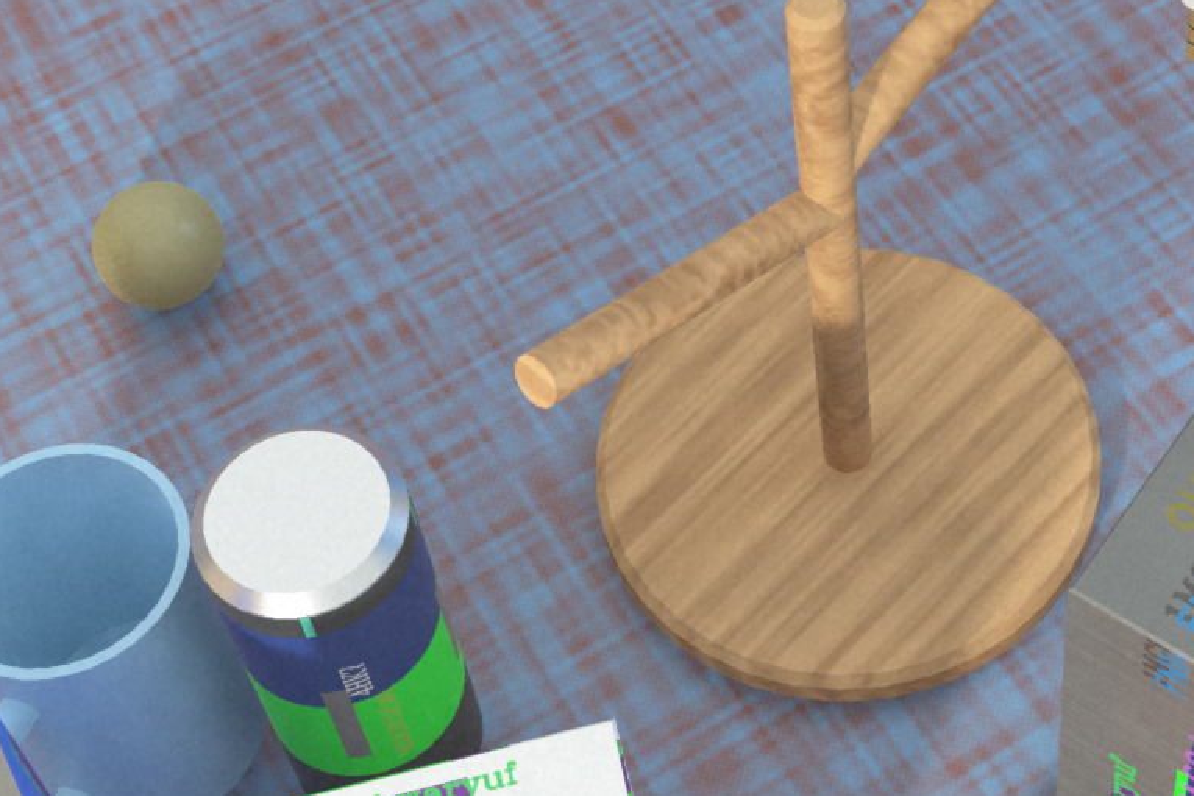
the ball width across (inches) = 1.5
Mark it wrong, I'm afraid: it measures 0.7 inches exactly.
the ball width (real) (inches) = 0.7
